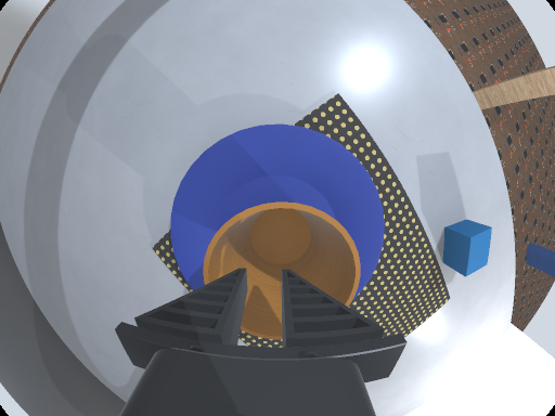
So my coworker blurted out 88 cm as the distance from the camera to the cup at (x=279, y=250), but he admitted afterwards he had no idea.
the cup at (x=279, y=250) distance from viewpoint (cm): 19
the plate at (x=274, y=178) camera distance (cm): 19
